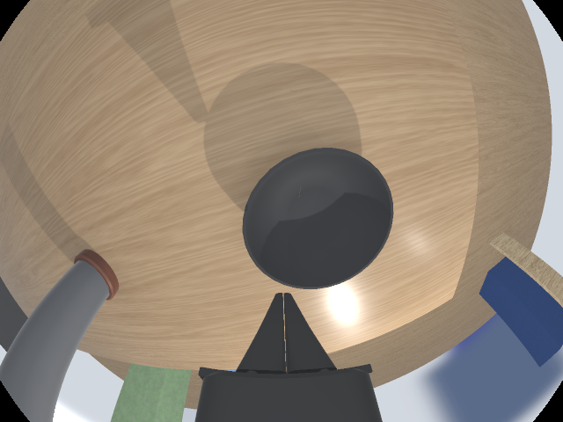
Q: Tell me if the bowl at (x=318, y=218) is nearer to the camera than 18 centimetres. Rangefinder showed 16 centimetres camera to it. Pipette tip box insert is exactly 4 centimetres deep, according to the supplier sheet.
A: yes
